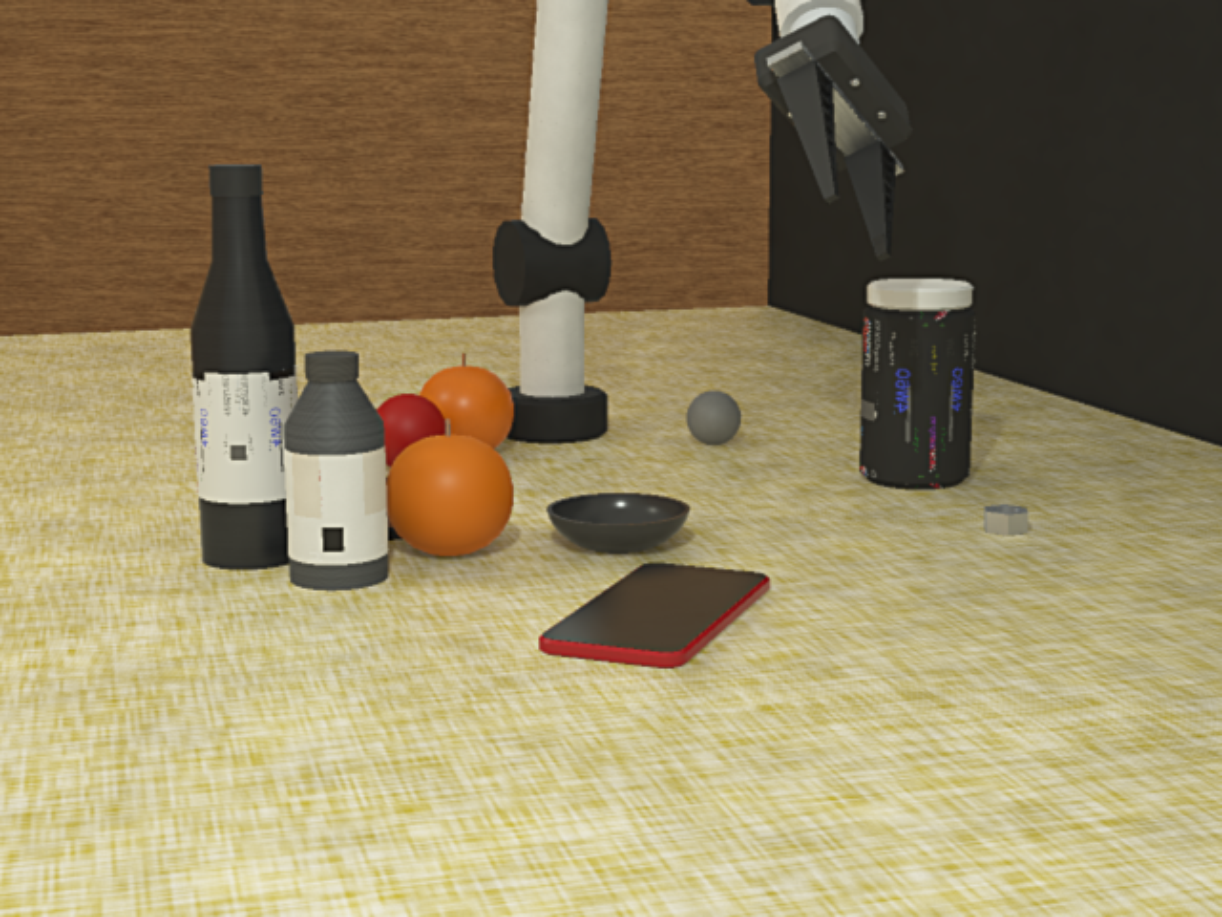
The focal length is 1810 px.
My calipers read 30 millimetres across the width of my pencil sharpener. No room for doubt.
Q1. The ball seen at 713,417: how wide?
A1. 41 millimetres

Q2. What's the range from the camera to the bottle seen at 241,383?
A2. 1028 millimetres

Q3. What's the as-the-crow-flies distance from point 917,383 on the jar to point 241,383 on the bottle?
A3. 465 millimetres

